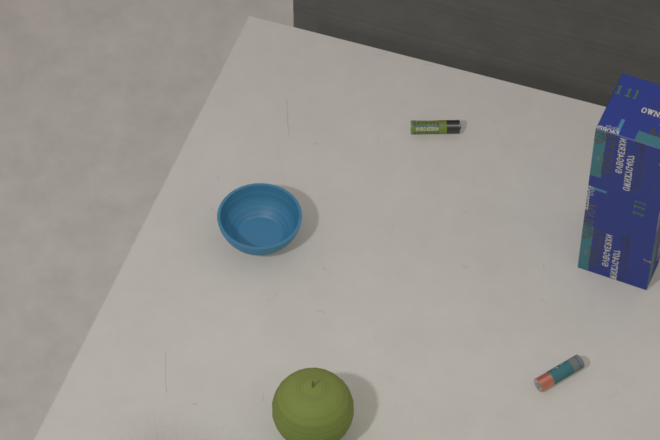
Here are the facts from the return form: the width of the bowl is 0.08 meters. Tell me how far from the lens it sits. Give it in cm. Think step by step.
True size = 8.0 cm (from the question)
Edges: (217, 219), (301, 219)
Apparent size = 301 - 217 = 84 px
Focal length: about 2520 px
Depth = focal length * true size / apparent size = 2520 * 8.0 / 84 = 240.0 cm
